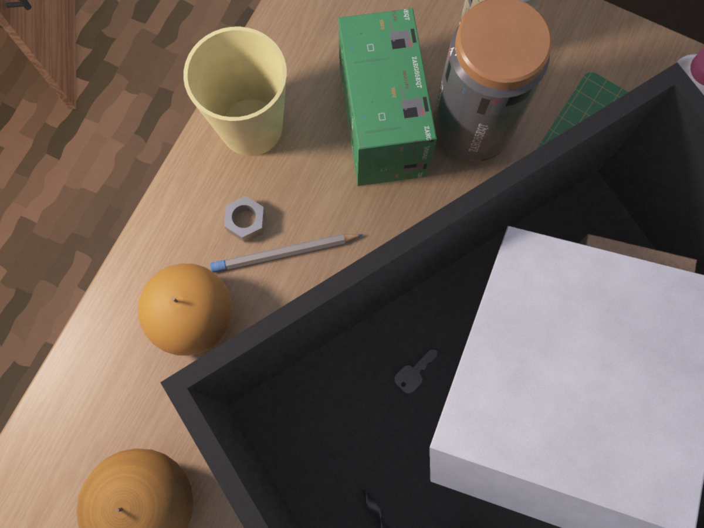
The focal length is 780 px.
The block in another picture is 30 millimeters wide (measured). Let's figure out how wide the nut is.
36 millimeters, roughly.
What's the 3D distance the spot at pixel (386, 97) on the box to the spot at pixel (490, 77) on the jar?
I get 97 millimeters.
